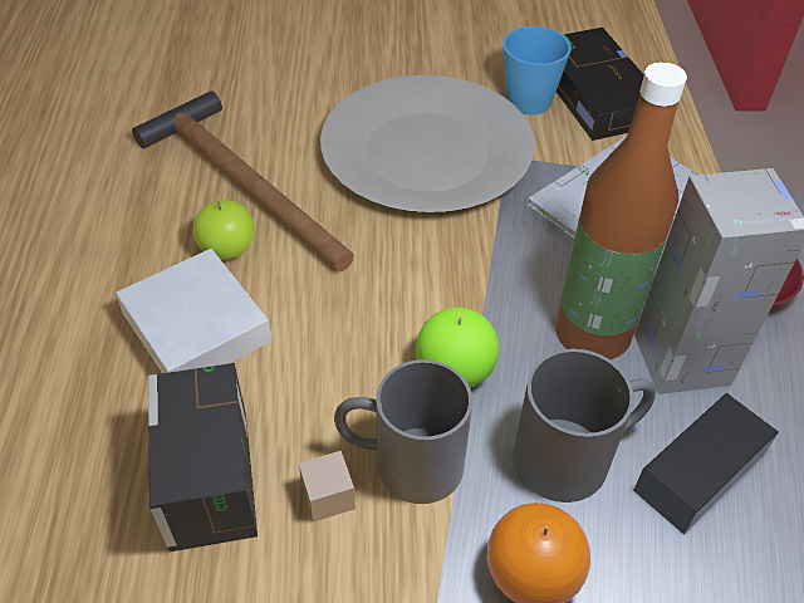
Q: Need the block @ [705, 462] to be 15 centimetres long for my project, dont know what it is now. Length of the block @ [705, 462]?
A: Roughly 12.3 centimetres.
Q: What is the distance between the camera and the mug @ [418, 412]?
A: I'd estimate 77.2 centimetres.
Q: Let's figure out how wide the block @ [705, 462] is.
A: 5.7 centimetres, roughly.
